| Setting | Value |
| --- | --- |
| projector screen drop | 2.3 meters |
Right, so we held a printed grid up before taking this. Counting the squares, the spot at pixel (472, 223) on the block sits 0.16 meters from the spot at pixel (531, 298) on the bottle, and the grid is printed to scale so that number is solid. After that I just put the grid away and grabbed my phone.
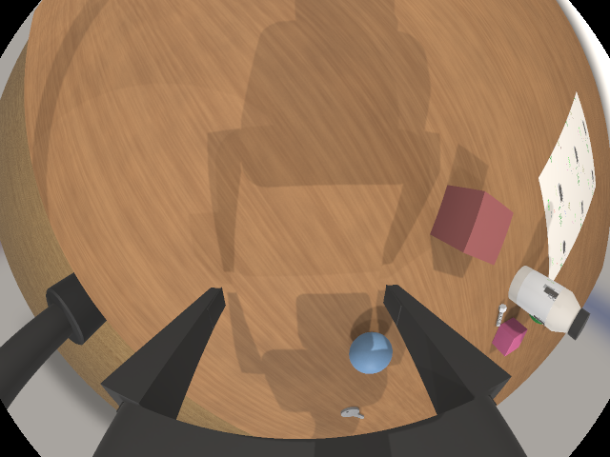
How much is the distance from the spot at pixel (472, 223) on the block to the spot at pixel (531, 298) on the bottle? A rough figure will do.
0.16 meters
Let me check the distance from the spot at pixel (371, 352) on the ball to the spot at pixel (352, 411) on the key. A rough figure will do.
Approximately 0.15 meters
